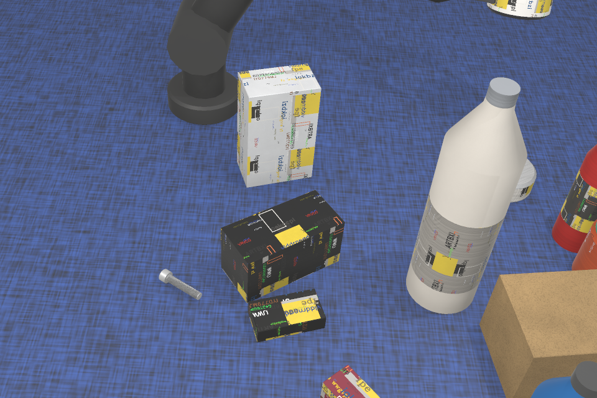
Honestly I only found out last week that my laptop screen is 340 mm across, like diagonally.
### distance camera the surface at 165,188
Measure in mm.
About 1017 mm.

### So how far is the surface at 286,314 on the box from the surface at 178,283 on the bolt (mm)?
About 141 mm.

